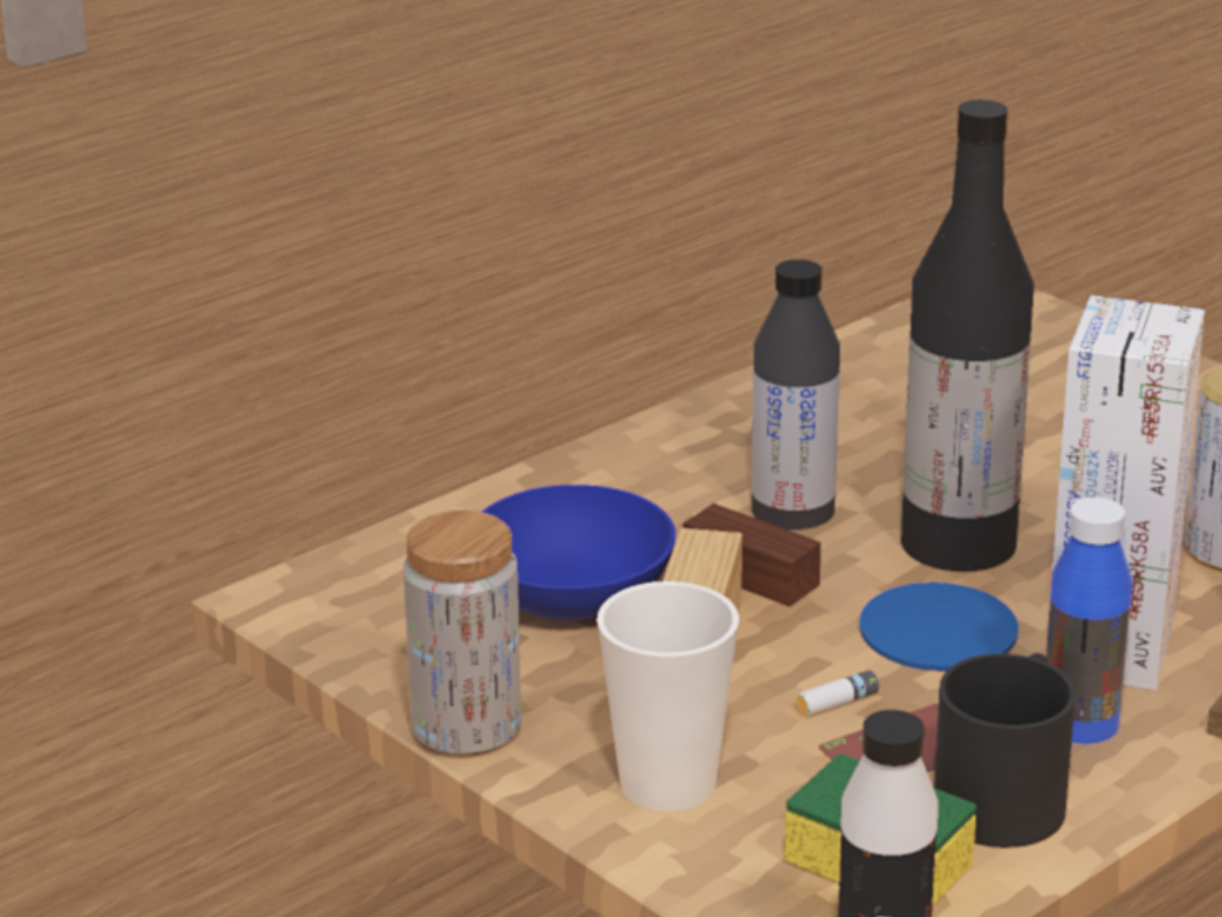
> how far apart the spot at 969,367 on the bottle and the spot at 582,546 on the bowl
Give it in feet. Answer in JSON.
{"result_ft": 0.9}
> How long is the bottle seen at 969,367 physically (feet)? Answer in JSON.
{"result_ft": 1}
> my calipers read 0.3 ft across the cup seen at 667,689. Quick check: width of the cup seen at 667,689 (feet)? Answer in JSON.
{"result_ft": 0.3}
